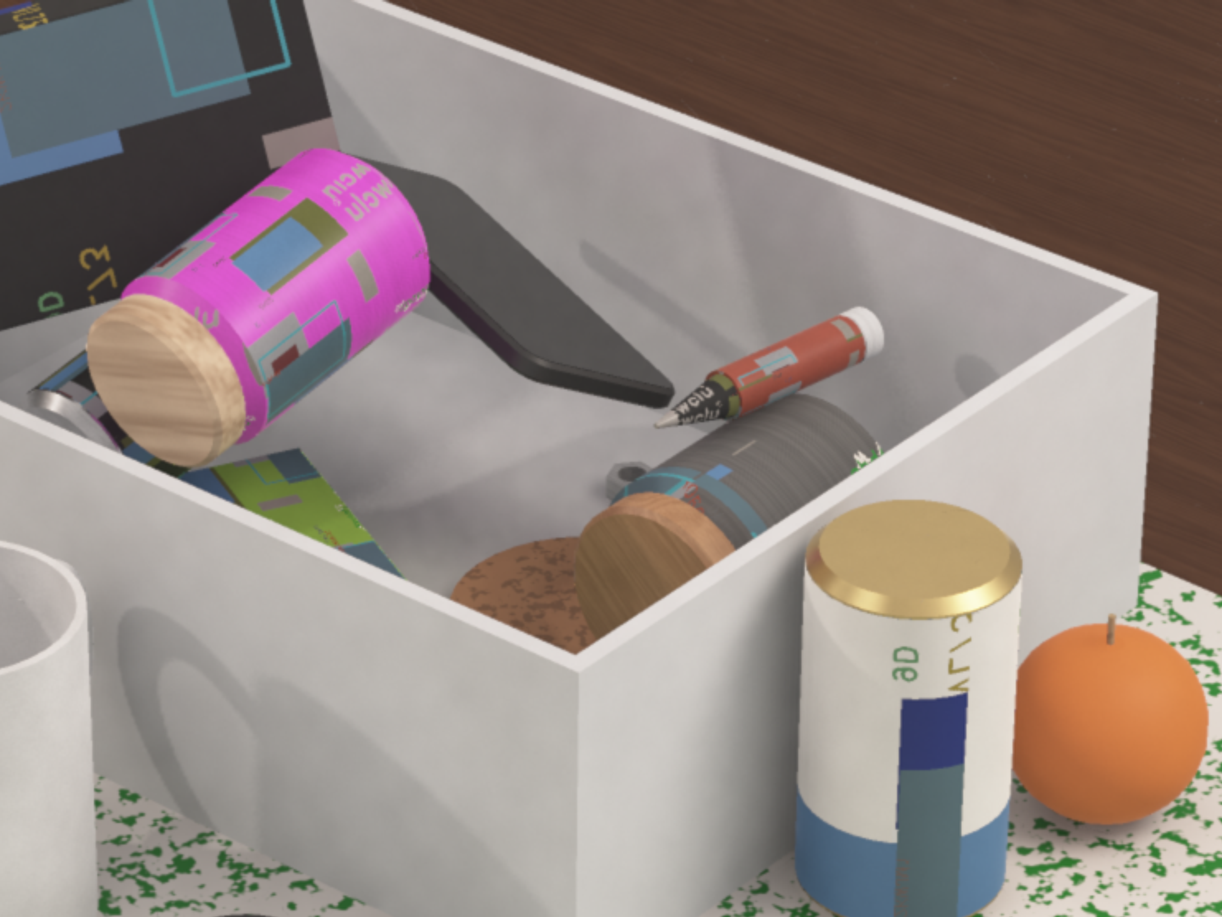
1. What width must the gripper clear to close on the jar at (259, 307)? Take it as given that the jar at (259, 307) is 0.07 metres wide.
0.07 metres
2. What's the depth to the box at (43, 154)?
2.29 metres
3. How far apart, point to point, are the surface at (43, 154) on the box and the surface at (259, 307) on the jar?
0.13 metres
